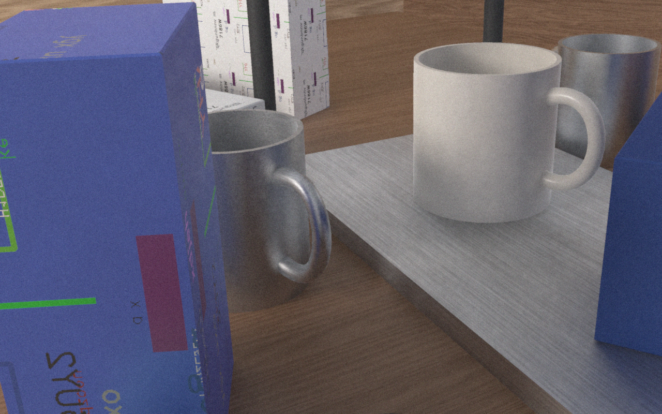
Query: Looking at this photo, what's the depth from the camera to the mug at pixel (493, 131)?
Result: 0.468 m
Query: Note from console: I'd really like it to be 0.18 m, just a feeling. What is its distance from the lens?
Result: 0.468 m
